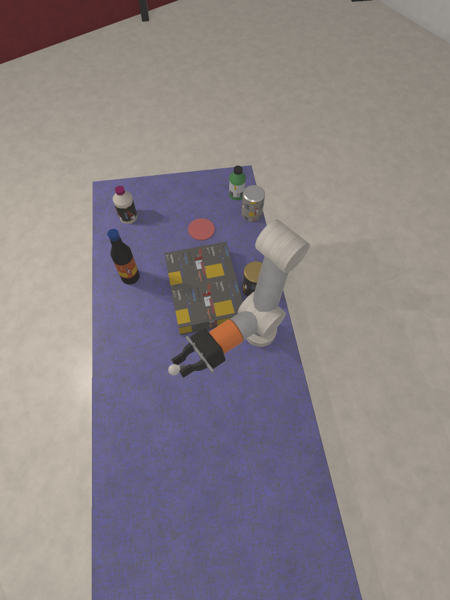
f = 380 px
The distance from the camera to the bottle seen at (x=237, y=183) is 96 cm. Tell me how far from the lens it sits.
96 cm
